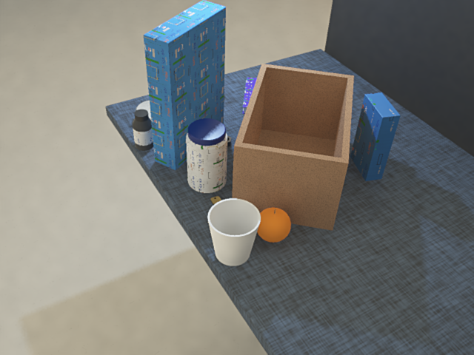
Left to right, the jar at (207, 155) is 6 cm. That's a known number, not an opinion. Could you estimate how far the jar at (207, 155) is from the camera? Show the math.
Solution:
Physical size ≈ 6.0 cm (as stated)
Edges: (187, 155), (226, 155)
Size in the image = 226 − 187 = 39 px
Focal length ≈ 510 px
Distance from the camera = focal length × physical size / size in the image = 510 × 6.0 / 39 = 78.5 cm
